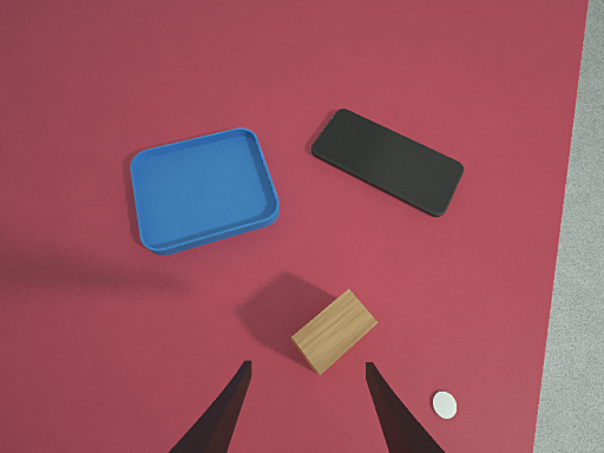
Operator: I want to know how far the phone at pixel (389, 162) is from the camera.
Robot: 0.33 m
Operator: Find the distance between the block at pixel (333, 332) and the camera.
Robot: 0.22 m
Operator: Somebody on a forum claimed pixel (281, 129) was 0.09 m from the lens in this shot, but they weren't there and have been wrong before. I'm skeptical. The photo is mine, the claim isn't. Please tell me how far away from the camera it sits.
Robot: 0.35 m
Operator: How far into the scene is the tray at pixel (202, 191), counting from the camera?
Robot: 0.31 m
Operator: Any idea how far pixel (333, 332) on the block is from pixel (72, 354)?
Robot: 0.21 m
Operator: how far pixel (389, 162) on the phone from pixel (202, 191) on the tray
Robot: 0.2 m
